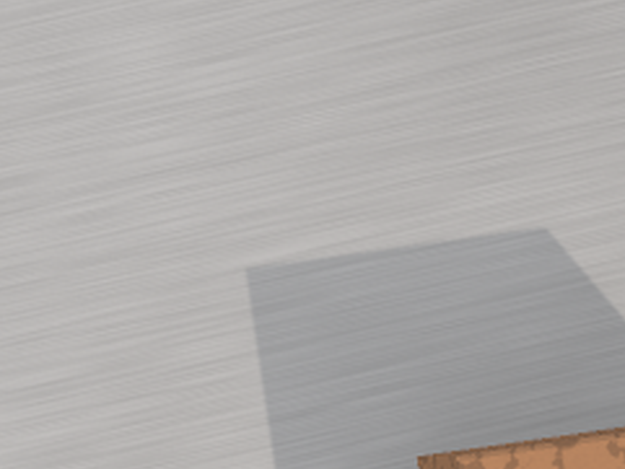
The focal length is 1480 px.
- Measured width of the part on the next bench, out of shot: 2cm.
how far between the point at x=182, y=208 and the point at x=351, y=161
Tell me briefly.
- Between the point at x=182, y=208 and the point at x=351, y=161, the distance is 3.4cm.
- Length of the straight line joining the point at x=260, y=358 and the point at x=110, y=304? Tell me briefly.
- The 3D distance between the point at x=260, y=358 and the point at x=110, y=304 comes to 3cm.
